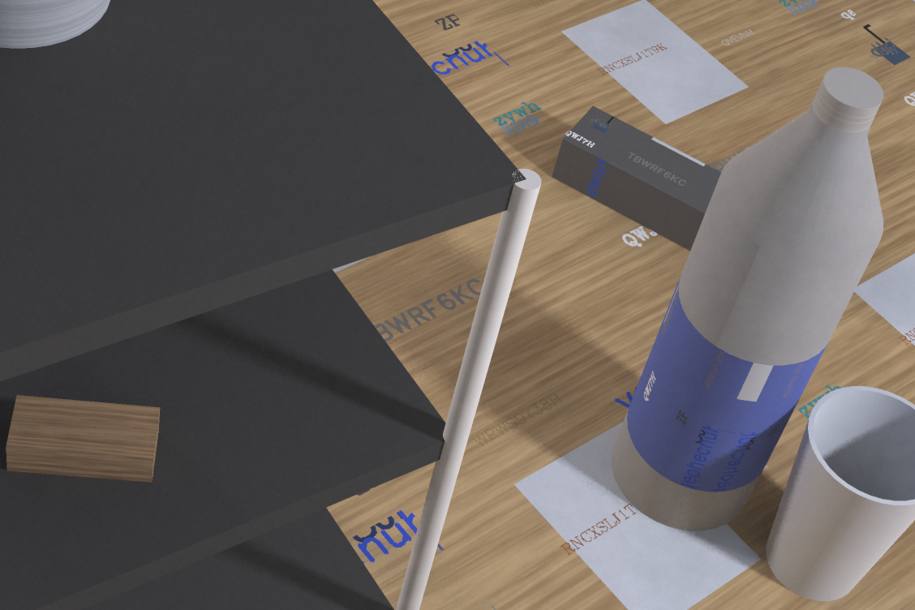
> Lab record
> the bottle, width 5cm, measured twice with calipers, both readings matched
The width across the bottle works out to 5cm.
